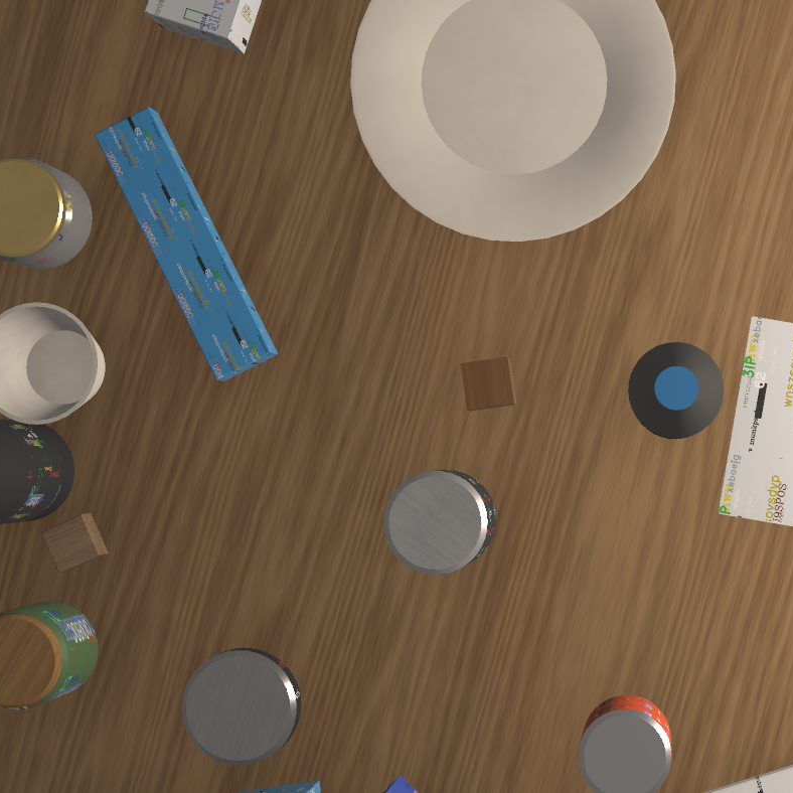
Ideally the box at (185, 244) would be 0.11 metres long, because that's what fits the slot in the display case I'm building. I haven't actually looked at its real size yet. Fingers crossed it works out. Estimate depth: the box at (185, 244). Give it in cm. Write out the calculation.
Physical size ≈ 20.7 cm
Edge pixels: (123, 119), (248, 368)
Apparent size = √((248 − 123)² + (368 − 119)²) = 279 px
Focal length ≈ 2700 px
Depth = focal length × physical size ÷ apparent size = 2700 × 20.7 ÷ 279 = 200.3 cm
